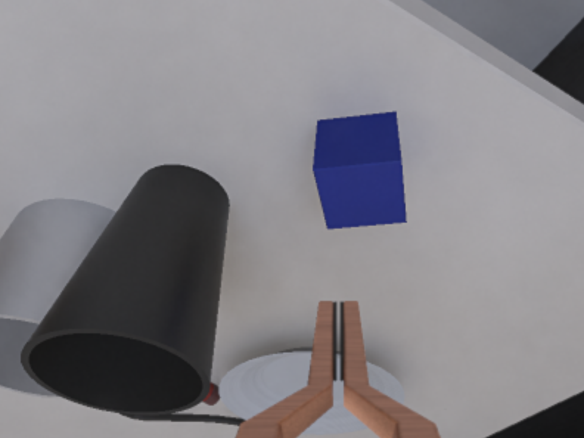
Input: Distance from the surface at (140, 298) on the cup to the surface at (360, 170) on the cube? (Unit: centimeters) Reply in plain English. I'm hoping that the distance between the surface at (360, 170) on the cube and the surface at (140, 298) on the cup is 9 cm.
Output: ~10 cm
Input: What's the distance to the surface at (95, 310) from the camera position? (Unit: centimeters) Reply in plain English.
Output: The depth is 19 cm.
